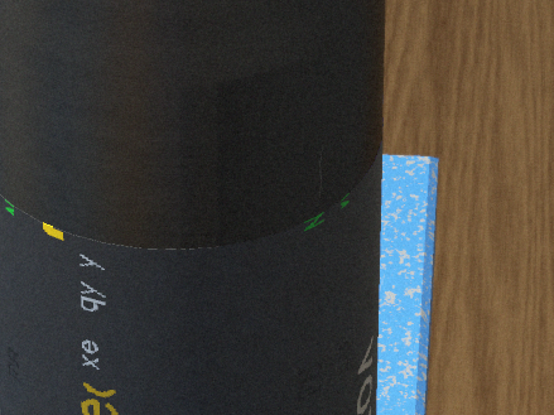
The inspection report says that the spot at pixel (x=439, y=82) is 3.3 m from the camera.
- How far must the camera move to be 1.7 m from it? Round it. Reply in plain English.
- That comes to 1.6 m.
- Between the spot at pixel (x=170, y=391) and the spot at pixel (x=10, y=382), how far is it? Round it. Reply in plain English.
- I get 0.05 m.
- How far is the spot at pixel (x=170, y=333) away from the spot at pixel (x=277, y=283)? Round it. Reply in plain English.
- Straight line: 0.03 m.
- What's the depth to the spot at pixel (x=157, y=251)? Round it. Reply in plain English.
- It's 1.16 m away.
